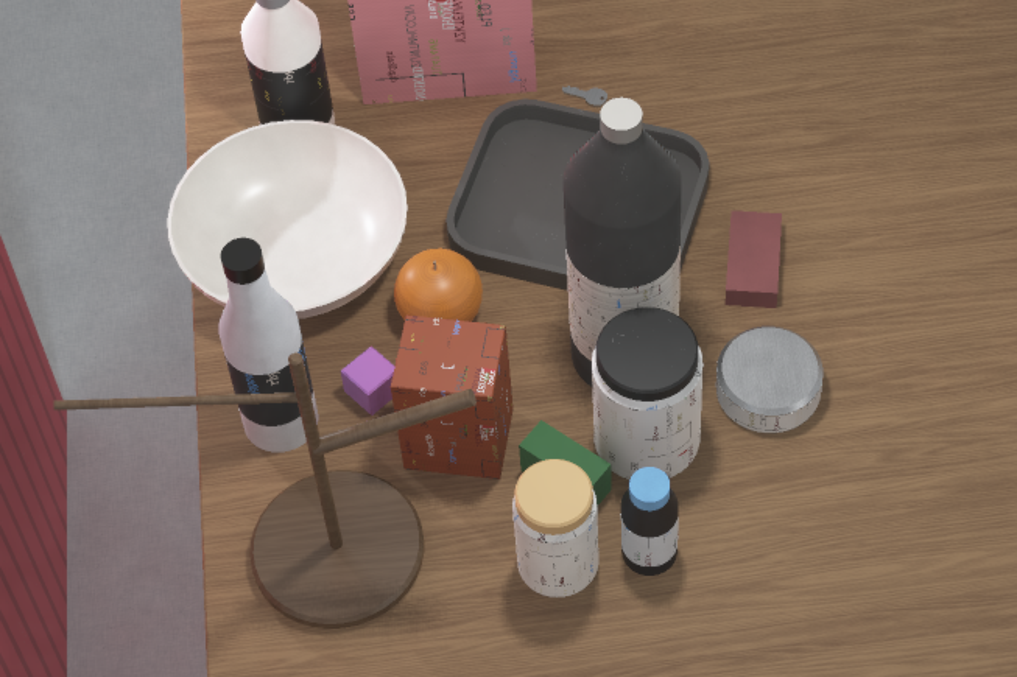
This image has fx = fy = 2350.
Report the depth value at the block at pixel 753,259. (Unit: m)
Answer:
1.95 m
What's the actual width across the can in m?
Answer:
0.08 m
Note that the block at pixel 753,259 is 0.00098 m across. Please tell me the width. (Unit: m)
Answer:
About 0.04 m, going by the photo. Is 0.00098 m a typo?
